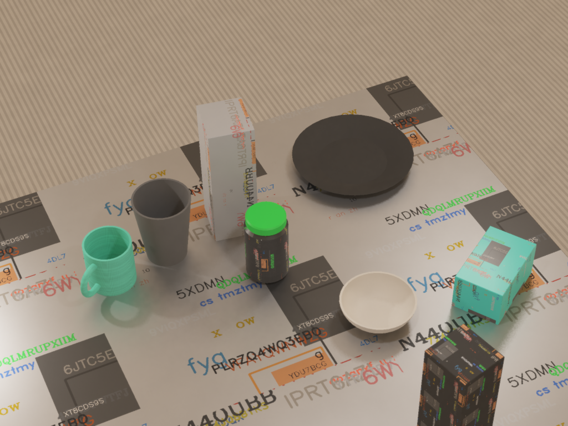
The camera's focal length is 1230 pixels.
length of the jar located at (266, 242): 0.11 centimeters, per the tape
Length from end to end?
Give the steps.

0.11 centimeters can't be right, so I'll go by the picture.
Depth ≈ 181.0 cm
Opposite edges: (265, 201), (267, 282)
Apparent span = √((267 − 265)² + (282 − 201)²) = 81 px
Physical span = depth × apparent span / focal length = 181.0 × 81 / 1230 = 11.9 cm
